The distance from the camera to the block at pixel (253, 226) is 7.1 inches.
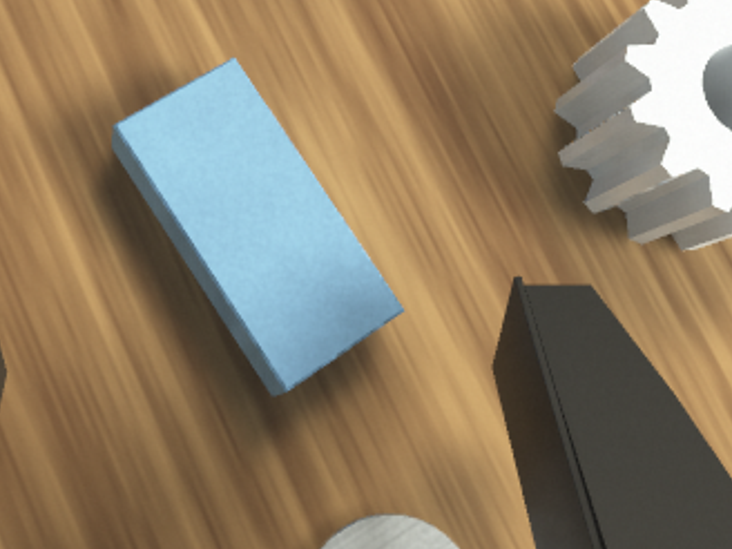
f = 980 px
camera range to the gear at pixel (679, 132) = 7.5 inches
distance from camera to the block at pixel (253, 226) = 7.1 inches
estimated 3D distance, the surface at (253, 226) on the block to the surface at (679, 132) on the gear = 3.2 inches
